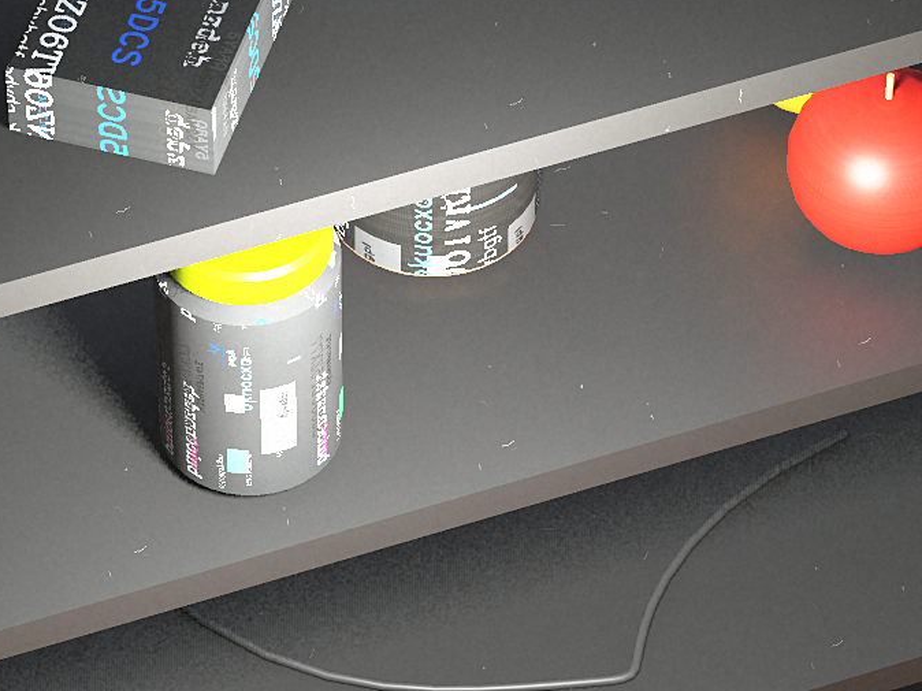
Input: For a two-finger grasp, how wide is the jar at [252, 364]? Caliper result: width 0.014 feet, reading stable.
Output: About 0.2 feet, going by the photo. Is 0.014 feet a typo?
